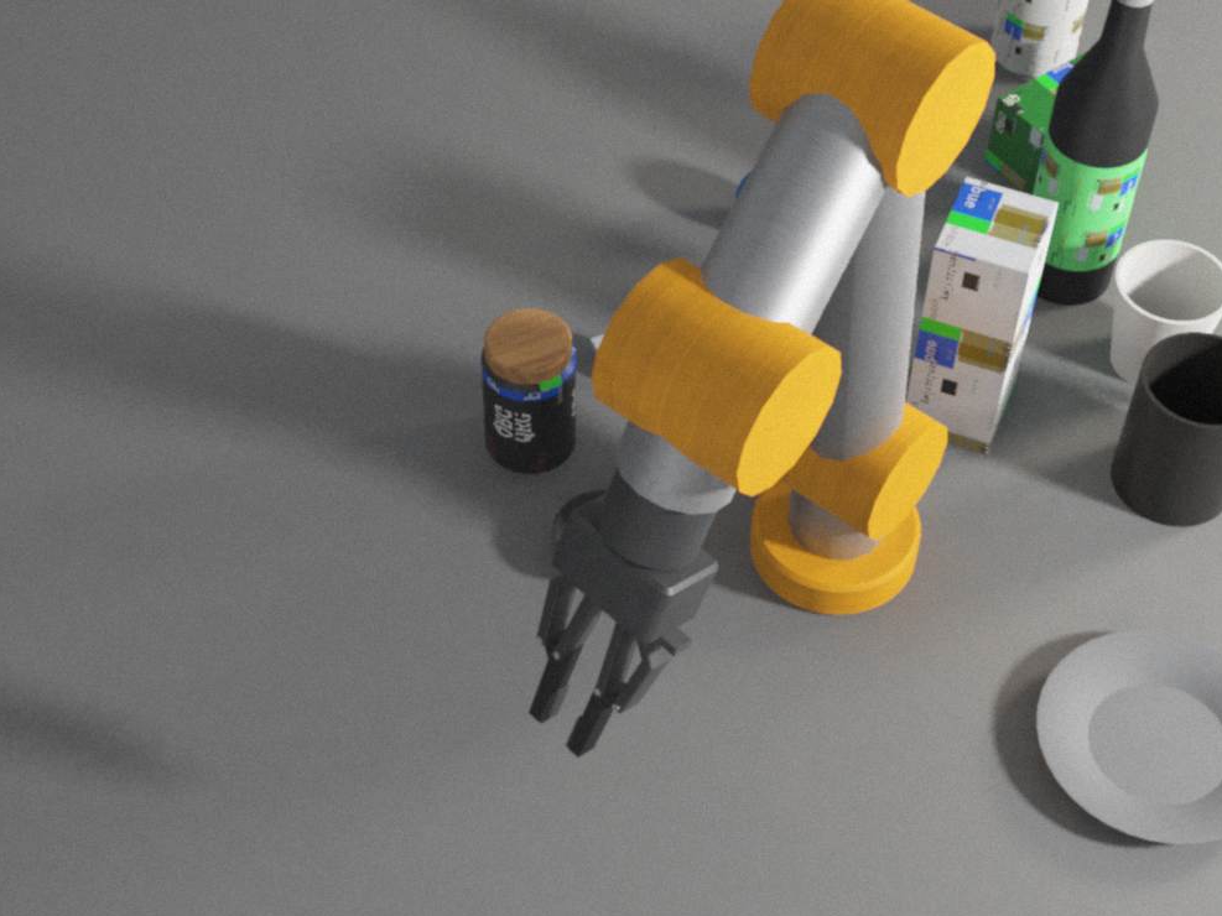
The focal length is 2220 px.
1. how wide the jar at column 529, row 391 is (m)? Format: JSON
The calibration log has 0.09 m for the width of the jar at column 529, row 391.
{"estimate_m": 0.09}
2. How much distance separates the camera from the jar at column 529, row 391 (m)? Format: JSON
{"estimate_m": 2.16}
